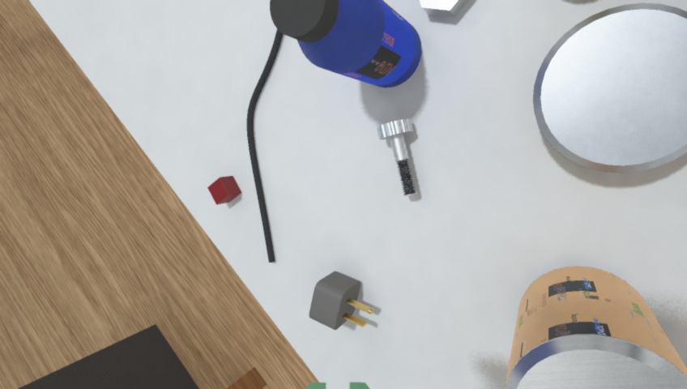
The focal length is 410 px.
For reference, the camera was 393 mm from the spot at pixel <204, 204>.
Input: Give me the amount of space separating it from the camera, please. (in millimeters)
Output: 393 mm
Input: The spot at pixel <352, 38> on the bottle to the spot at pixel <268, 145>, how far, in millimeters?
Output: 166 mm
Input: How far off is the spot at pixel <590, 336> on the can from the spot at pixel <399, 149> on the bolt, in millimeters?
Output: 160 mm
